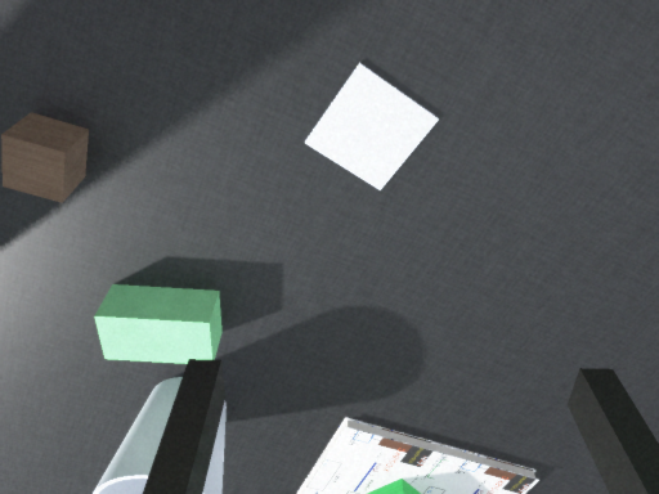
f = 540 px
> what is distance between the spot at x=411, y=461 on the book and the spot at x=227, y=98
About 334 millimeters.
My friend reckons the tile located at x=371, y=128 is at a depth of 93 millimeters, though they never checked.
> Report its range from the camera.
About 300 millimeters.
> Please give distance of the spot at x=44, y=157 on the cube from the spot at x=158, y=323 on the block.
About 121 millimeters.
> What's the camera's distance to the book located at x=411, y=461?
About 458 millimeters.
